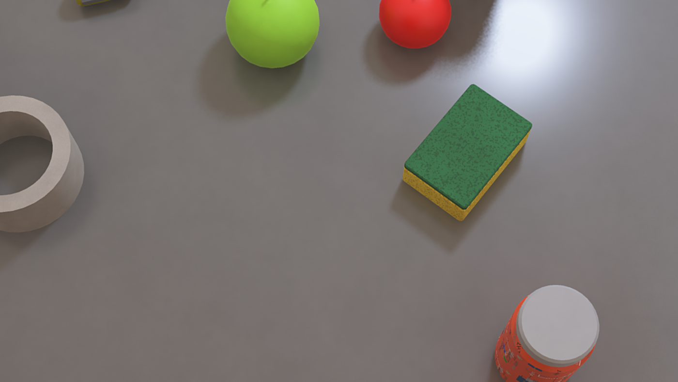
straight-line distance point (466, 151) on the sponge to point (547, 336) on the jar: 7.8 in
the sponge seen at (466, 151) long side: 4.1 in
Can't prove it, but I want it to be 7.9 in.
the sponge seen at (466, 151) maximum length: 4.1 in
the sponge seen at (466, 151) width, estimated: 2.7 in
